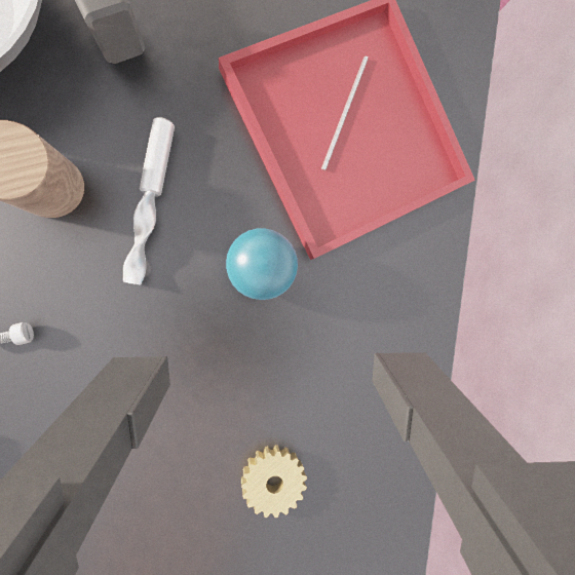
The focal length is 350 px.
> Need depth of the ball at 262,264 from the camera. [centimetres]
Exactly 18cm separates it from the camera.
18cm
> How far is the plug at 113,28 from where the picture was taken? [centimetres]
~18.2cm
